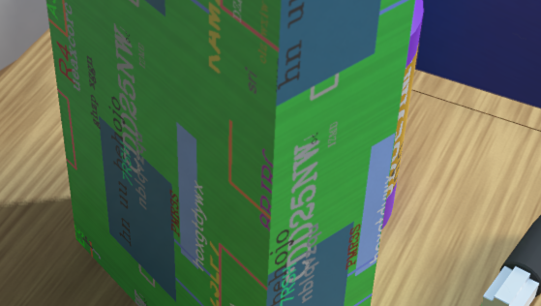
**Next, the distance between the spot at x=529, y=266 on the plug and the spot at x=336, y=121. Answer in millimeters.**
About 125mm apart.

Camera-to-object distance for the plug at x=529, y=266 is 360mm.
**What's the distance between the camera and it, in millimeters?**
It's 360mm, as stated.

